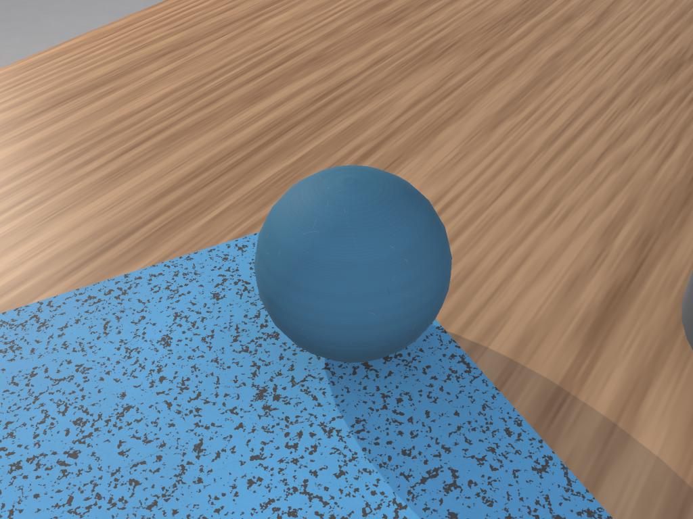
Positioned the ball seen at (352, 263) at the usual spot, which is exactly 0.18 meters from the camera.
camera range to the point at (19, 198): 0.297 meters
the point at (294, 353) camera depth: 0.221 meters
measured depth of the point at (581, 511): 0.175 meters
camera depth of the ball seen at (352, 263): 0.18 meters
